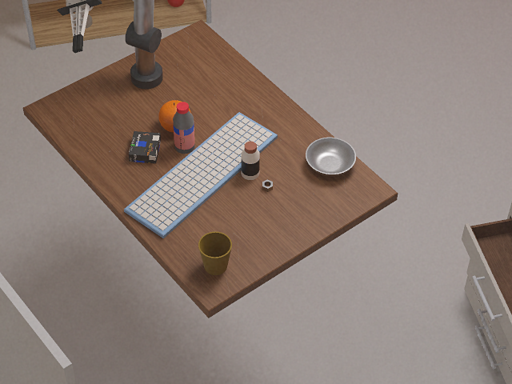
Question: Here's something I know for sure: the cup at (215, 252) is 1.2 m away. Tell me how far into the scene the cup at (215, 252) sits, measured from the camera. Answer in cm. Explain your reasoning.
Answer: Distance ~ 120.0 cm (given)
Answer: 120.0 cm
